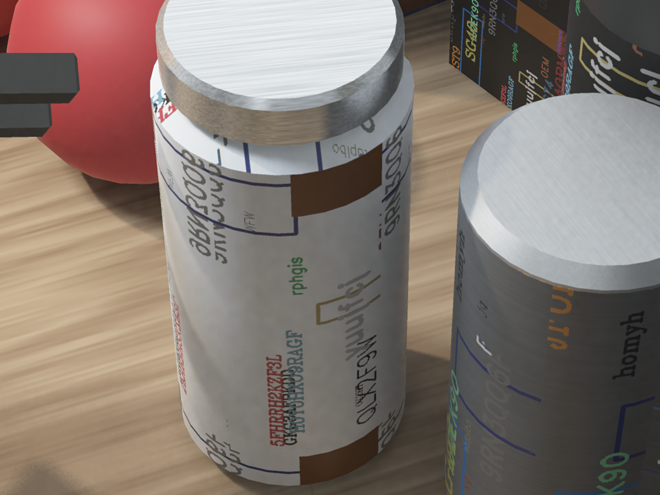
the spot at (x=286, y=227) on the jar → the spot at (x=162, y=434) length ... 11.8 cm
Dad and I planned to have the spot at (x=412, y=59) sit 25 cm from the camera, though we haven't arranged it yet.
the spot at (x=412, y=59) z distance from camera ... 69.8 cm
